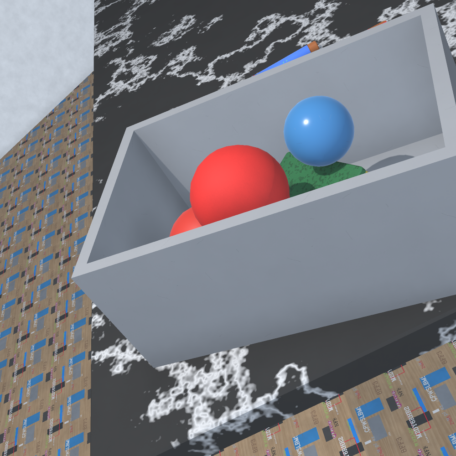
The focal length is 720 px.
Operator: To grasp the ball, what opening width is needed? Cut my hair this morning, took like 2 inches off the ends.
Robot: 2 inches
